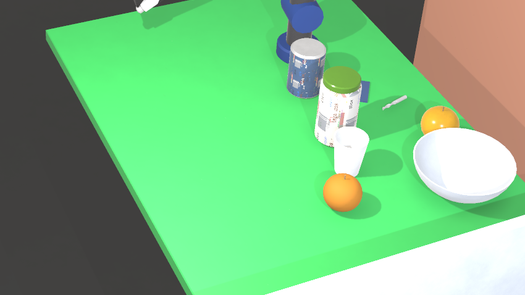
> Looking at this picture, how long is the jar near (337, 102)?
~16cm
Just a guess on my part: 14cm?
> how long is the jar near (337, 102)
~16cm
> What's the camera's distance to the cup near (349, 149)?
~218cm
